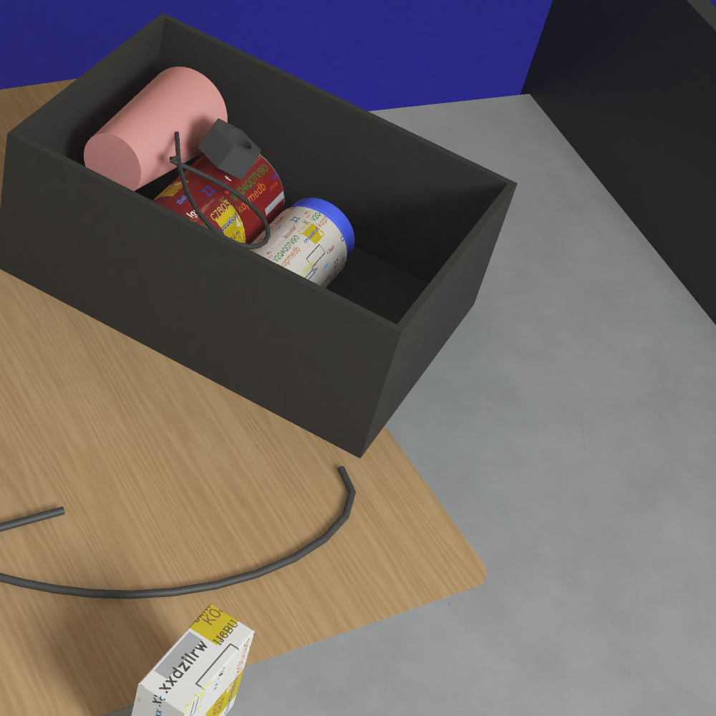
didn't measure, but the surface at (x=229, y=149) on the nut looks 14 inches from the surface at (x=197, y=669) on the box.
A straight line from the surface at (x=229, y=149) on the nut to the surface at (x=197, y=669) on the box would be 16.6 inches long.
